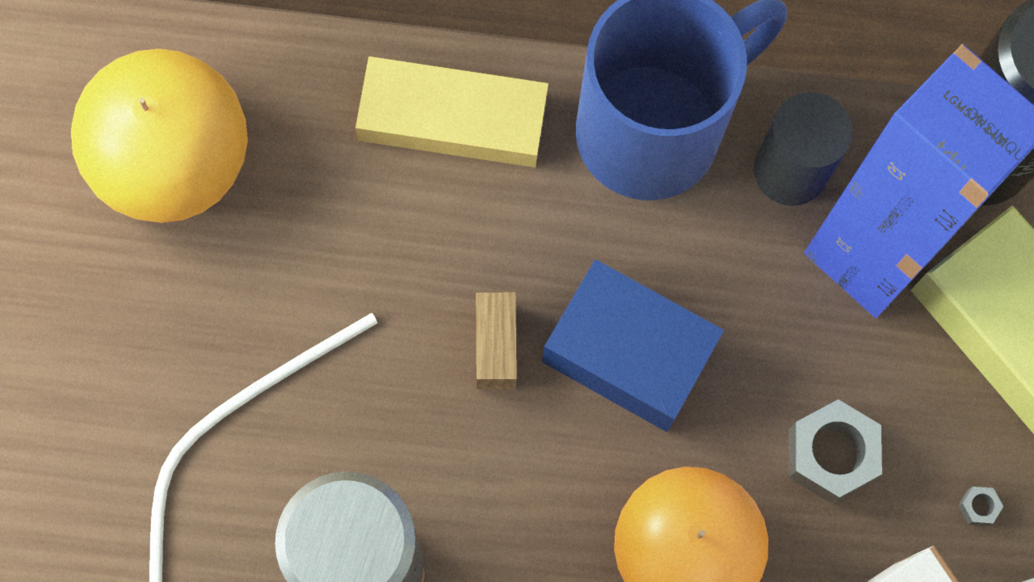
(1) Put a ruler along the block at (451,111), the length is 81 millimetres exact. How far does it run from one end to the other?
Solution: 81 millimetres
